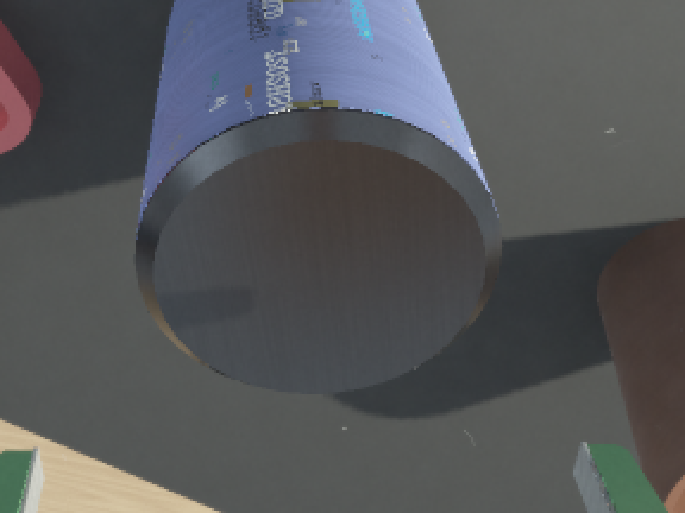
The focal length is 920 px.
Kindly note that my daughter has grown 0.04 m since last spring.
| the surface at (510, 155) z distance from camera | 0.3 m |
